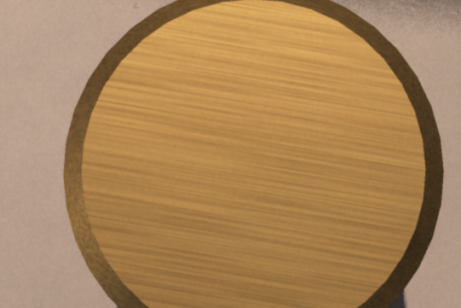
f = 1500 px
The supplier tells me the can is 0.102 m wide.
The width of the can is 0.102 m.
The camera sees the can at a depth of 0.4 m.
